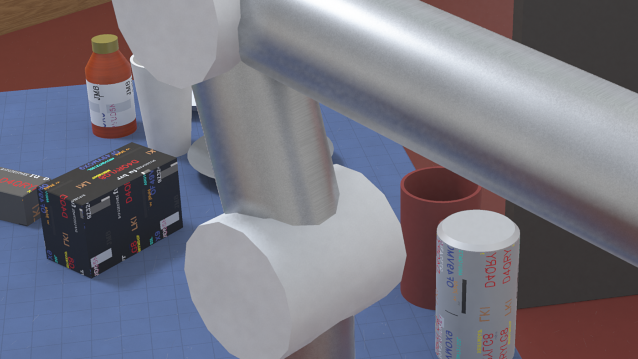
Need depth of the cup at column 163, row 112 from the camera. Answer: 1379 millimetres
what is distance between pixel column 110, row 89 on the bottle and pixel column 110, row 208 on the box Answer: 299 millimetres
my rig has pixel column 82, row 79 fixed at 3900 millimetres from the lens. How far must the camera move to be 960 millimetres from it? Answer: 2940 millimetres
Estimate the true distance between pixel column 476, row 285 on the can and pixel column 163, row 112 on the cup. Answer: 520 millimetres
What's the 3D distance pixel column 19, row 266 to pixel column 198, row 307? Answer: 426 millimetres
